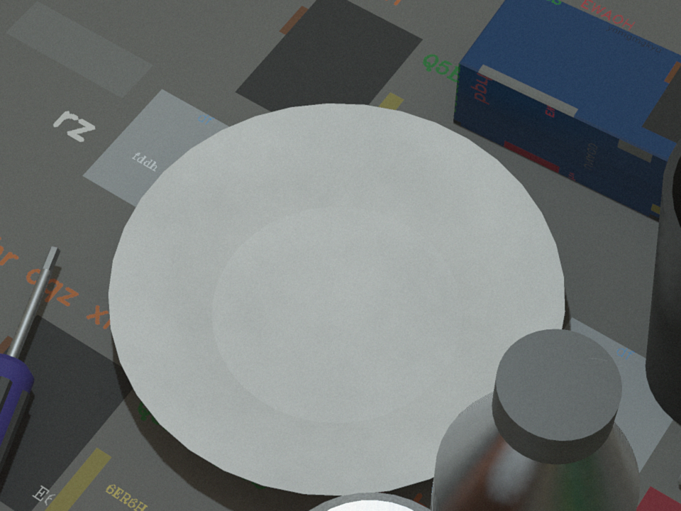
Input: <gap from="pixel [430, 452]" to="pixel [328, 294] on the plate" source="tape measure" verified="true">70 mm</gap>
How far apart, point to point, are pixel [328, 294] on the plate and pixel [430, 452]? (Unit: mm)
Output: 70
